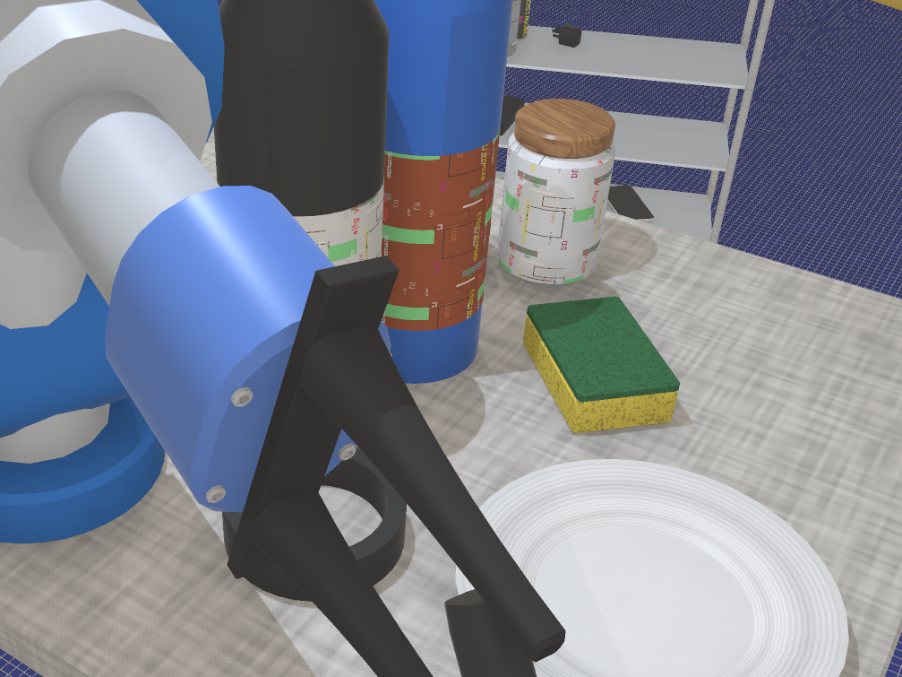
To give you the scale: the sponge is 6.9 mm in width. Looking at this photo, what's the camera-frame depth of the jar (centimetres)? I'd say 75.6 cm.
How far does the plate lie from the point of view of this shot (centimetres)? Depth: 56.7 cm.
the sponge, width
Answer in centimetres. Roughly 6.9 cm. The 6.9 mm figure must have the wrong number or unit.
